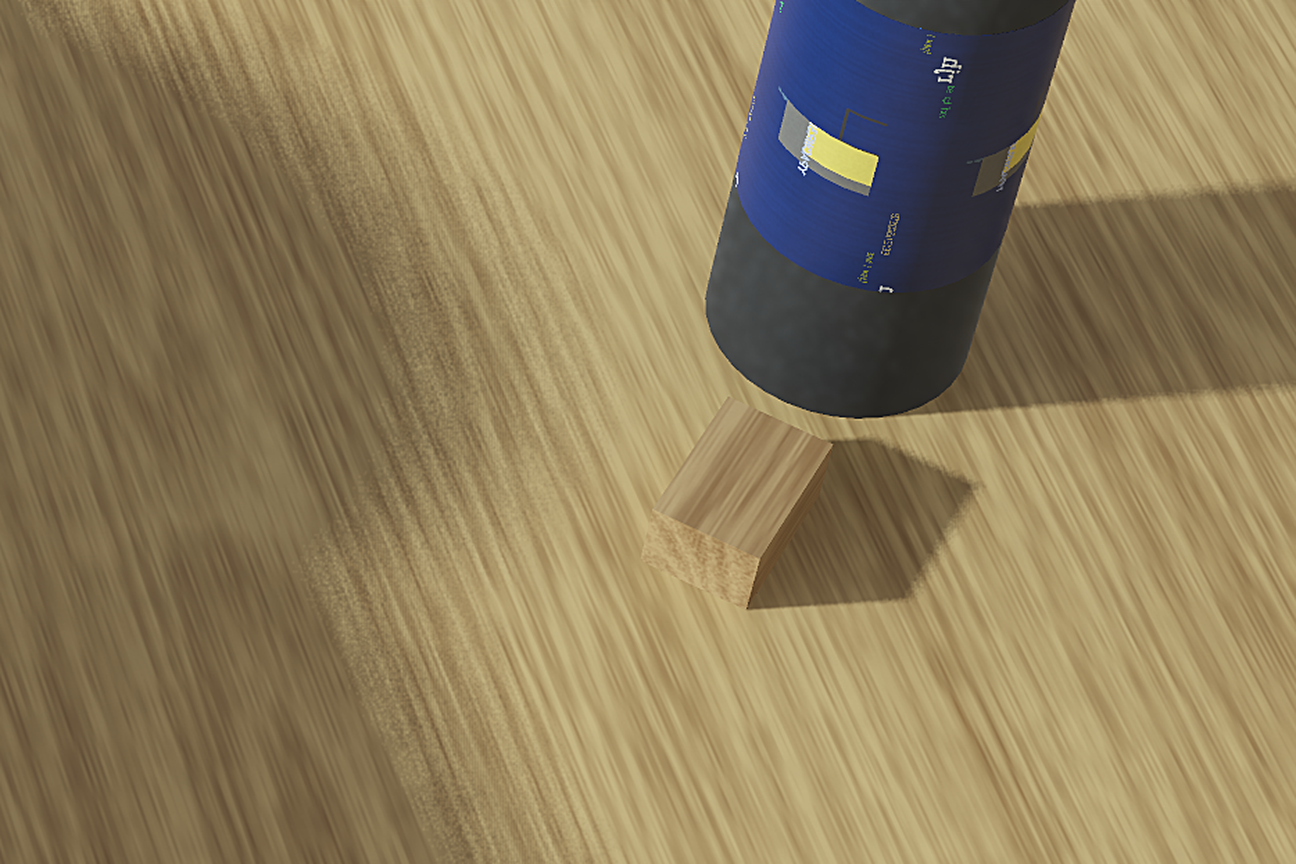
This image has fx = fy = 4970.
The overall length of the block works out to 4.1 centimetres.
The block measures 2.7 centimetres across.
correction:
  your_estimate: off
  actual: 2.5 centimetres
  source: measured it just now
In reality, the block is 2.5 centimetres wide.
